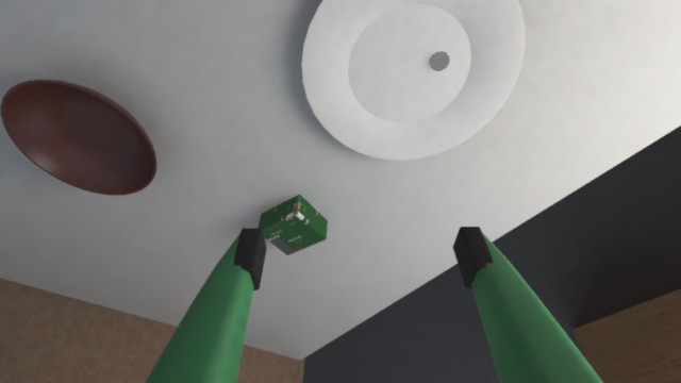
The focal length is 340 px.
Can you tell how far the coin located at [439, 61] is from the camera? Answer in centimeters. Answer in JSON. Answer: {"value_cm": 34.8}
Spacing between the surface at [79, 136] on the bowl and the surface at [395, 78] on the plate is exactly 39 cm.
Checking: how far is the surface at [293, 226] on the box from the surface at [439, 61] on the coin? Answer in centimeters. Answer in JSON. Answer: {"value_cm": 28}
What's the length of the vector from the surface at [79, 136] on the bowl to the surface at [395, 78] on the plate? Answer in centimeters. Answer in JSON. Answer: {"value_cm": 39}
